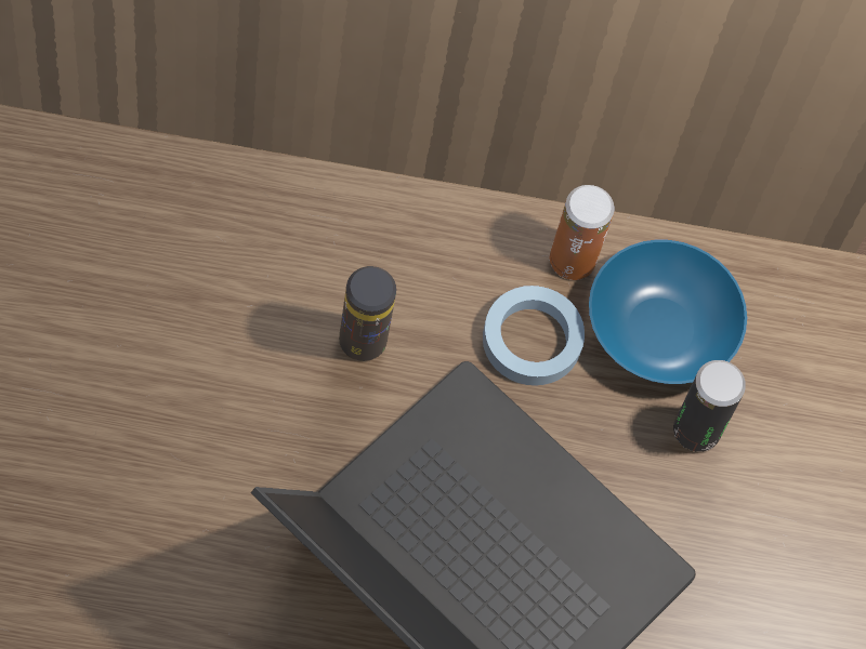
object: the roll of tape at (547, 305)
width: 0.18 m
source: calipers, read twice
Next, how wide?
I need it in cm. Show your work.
Real size = 18.0 cm (from the question)
No estimate is needed, so the answer is 18.0 cm.
